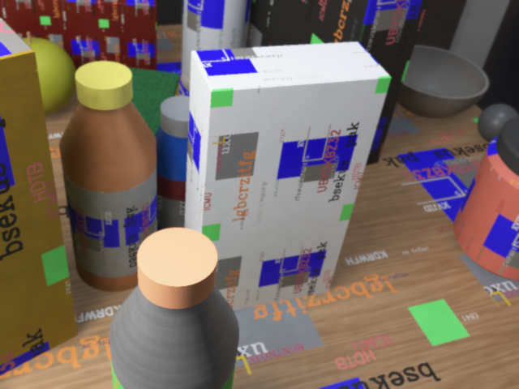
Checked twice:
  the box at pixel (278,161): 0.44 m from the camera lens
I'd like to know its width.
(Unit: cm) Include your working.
Depth ≈ 44.0 cm (given)
Endpoints: (186, 171), (360, 178)
Size in the image = sqrt((360 - 186)^2 + (178 - 171)^2) = 174 px
Focal length ≈ 590 px
Actual size = depth * size in the image / focal length = 44.0 * 174 / 590 = 13.0 cm
